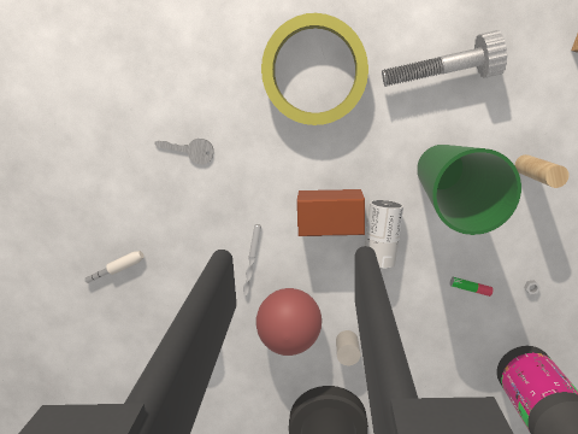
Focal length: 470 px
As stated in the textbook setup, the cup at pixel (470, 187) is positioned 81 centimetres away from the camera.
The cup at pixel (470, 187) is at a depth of 81 centimetres.
